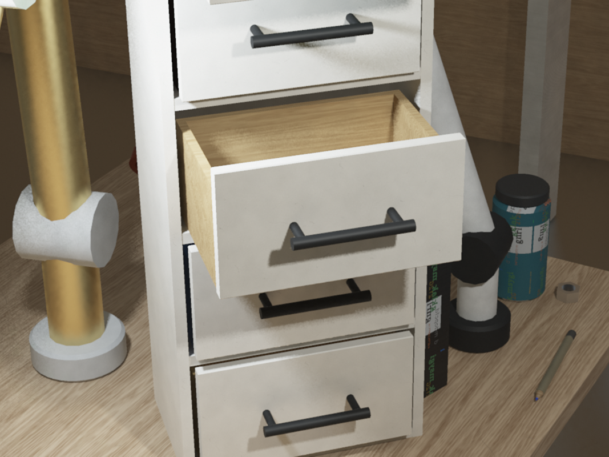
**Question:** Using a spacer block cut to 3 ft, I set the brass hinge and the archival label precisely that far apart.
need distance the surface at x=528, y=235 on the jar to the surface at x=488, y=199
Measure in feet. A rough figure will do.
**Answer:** 8

